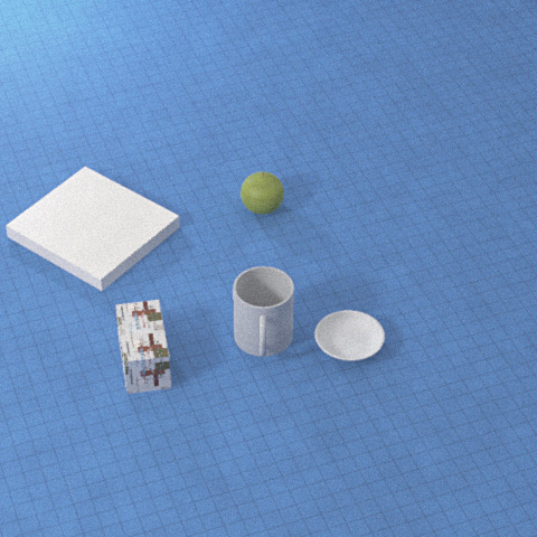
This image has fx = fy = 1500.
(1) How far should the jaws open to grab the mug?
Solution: 0.3 feet
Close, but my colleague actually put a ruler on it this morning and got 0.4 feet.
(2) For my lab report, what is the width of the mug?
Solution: 0.4 feet
